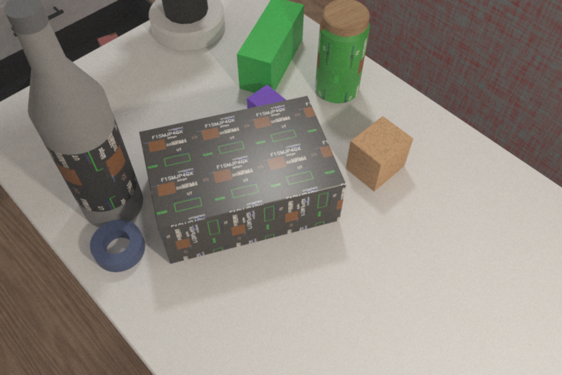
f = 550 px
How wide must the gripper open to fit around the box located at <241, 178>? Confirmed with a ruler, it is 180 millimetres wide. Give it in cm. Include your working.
Physical size ≈ 18.0 cm (as stated)
No estimate is needed, so the answer is 18.0 cm.
